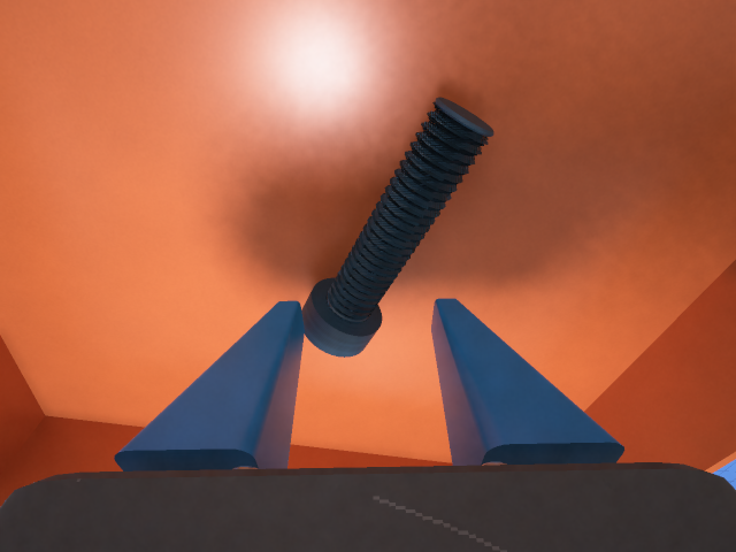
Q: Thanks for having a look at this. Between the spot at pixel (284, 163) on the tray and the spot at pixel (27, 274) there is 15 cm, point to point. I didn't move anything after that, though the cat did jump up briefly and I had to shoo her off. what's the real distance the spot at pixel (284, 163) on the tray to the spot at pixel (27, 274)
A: 15 cm
